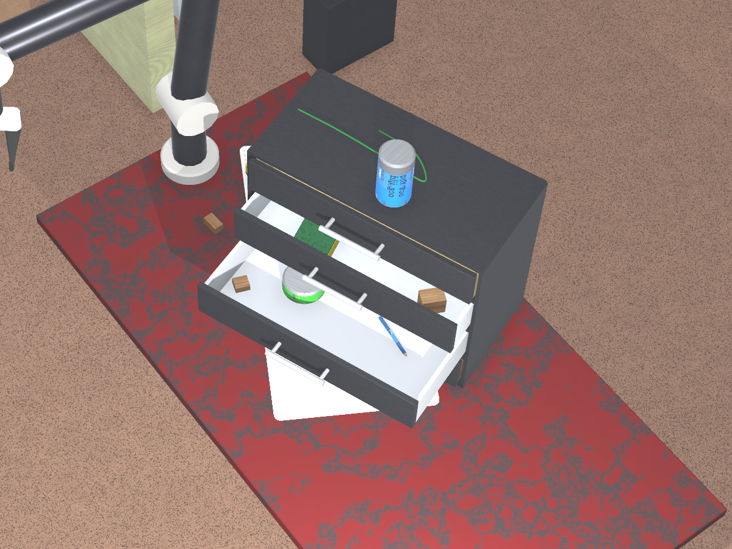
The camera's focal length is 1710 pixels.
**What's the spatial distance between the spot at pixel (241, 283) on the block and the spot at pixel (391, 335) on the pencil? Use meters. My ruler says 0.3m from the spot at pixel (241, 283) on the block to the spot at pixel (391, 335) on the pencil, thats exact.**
0.3m

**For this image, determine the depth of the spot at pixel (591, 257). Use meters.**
About 4.6m

